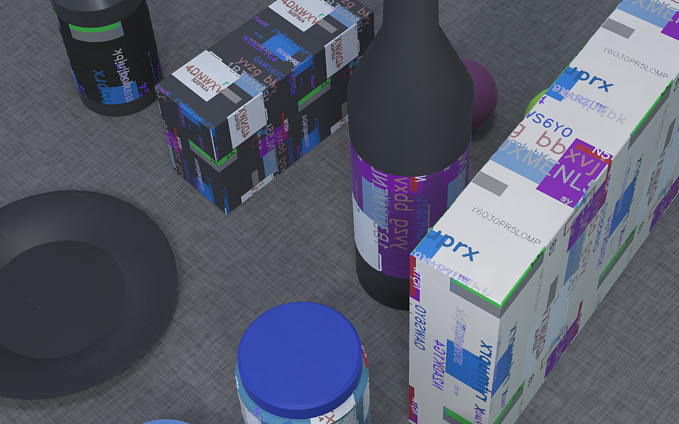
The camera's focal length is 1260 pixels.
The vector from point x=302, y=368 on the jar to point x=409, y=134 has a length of 14.9 centimetres.
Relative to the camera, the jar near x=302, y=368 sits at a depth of 69.1 centimetres.
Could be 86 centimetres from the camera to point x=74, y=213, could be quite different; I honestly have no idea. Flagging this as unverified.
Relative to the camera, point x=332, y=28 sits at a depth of 91 centimetres.
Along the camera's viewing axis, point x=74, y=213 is 92.6 centimetres out.
